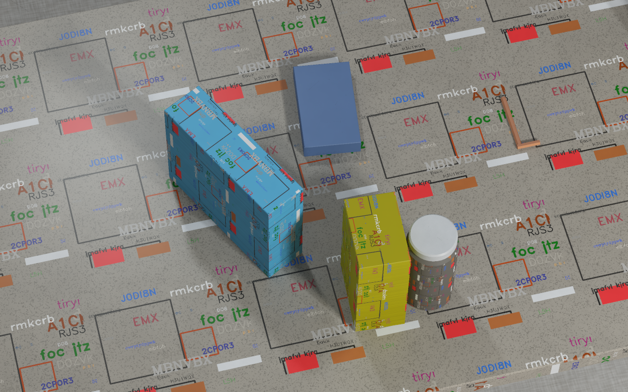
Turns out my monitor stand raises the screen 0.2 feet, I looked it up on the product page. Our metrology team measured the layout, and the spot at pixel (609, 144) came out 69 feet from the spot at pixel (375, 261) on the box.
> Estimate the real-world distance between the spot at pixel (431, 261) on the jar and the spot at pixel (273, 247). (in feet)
0.7 feet
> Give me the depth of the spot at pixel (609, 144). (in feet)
10.3 feet
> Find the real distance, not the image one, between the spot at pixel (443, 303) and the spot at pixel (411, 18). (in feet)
1.5 feet
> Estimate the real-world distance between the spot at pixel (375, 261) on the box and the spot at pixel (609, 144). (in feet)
That 69 feet doesn't fit this picture. I'd estimate 1.5 feet.
